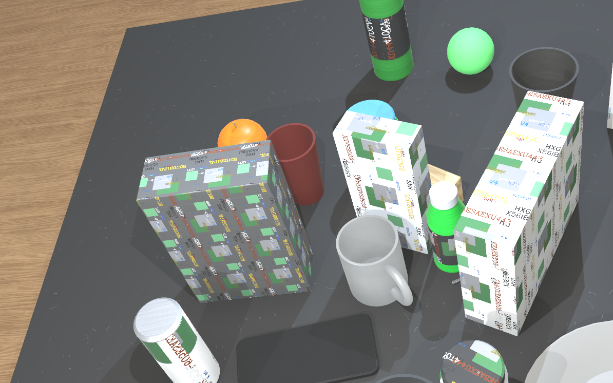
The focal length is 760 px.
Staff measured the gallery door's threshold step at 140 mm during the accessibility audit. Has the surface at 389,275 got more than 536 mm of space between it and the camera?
Yes

